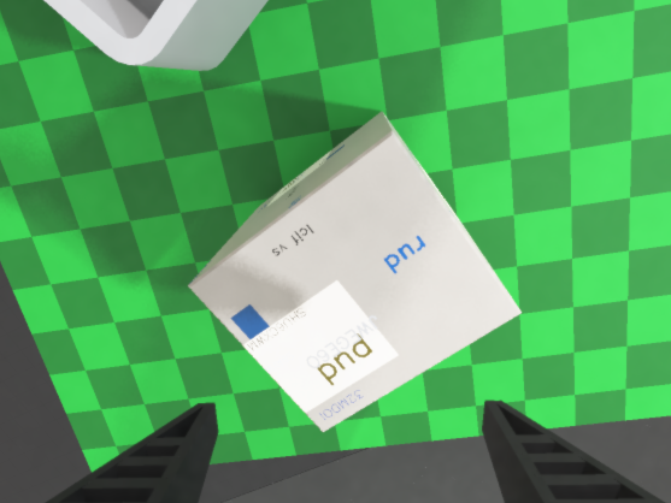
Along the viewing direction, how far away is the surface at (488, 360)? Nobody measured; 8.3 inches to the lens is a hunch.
9.8 inches
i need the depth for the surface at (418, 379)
10 inches
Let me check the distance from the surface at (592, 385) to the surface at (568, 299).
2.1 inches
